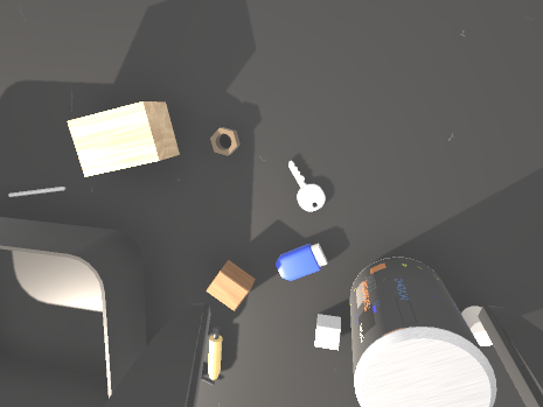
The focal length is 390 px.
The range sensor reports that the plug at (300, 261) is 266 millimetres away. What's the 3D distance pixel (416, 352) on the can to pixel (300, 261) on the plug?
104 millimetres
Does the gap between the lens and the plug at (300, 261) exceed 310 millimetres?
No
